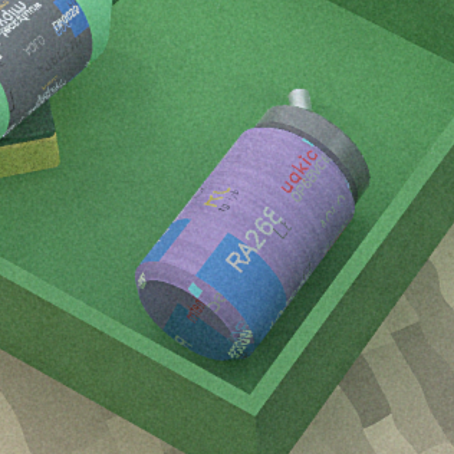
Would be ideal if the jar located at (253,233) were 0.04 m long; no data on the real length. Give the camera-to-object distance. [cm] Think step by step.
True span ≈ 12.4 cm
Endpoints: (172, 338), (337, 127)
Span in pixels = sqrt((337 - 172)^2 + (338 - 127)^2) = 268 px
Focal length ≈ 2710 px
Depth = focal length * true span / span in pixels = 2710 * 12.4 / 268 = 125.4 cm
